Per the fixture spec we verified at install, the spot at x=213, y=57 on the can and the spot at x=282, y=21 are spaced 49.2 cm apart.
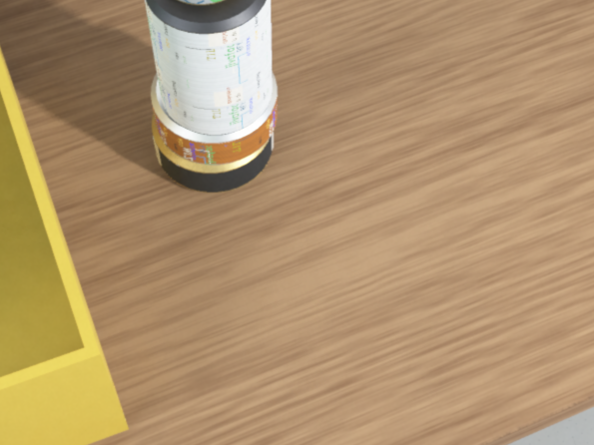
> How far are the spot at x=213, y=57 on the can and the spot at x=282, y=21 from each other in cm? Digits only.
49.2
